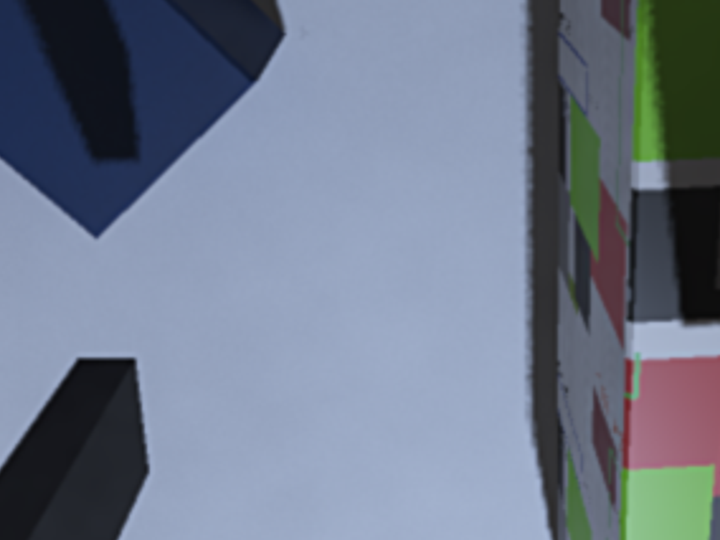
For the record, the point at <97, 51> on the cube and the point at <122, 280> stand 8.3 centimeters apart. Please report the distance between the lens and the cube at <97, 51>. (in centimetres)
16.6

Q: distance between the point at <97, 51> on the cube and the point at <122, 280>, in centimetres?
8.3

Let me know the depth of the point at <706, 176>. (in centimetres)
14.2

